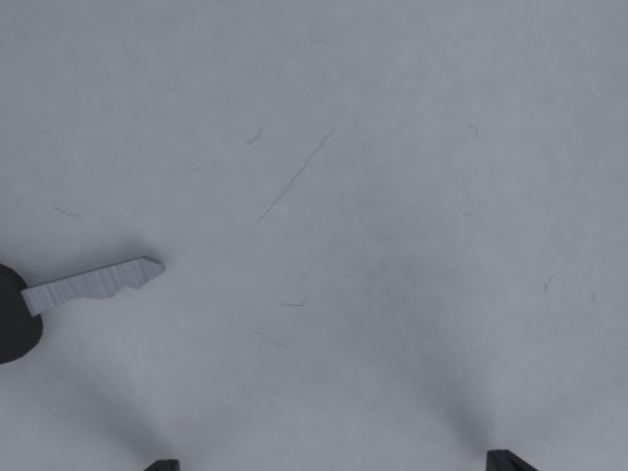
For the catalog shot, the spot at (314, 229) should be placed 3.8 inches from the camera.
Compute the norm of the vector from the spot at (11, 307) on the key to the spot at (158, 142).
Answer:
about 1.8 inches
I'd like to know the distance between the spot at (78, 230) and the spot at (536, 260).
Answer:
about 3.7 inches
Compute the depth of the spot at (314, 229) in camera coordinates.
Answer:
about 3.9 inches
